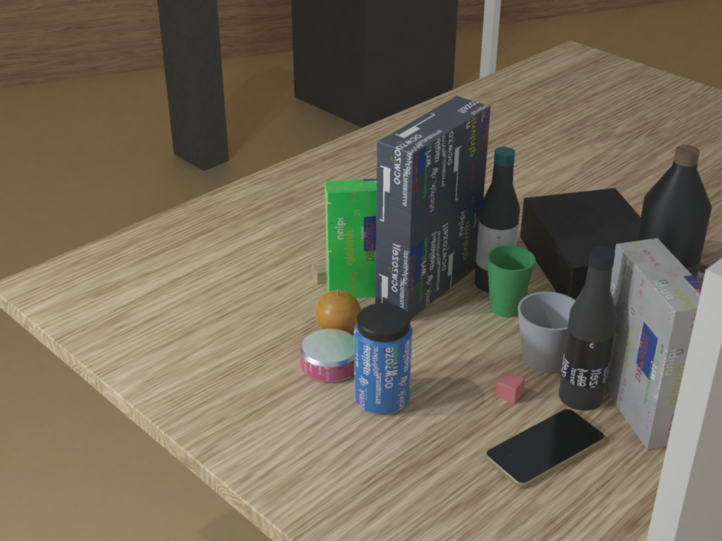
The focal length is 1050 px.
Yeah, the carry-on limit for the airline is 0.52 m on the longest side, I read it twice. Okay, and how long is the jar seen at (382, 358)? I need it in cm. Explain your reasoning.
Depth ≈ 137.6 cm
Endpoints: (383, 303), (383, 413)
Apparent size = 413 - 303 = 110 px
Actual size = depth * apparent size / focal length = 137.6 * 110 / 1050 = 14.4 cm
